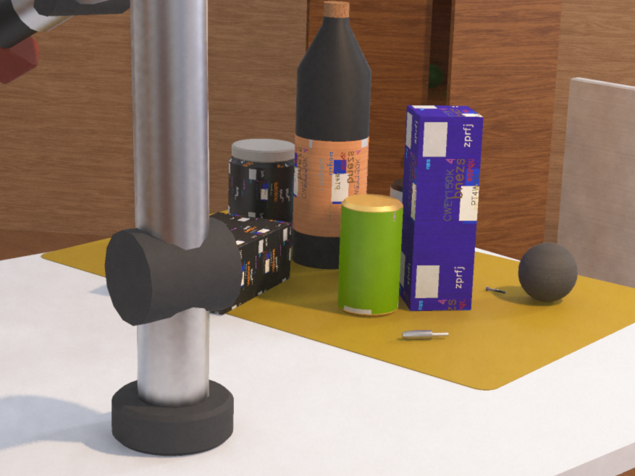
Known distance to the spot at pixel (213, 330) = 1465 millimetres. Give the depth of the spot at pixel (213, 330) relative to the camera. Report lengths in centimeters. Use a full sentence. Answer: The distance from the camera to the spot at pixel (213, 330) is 146.5 cm.
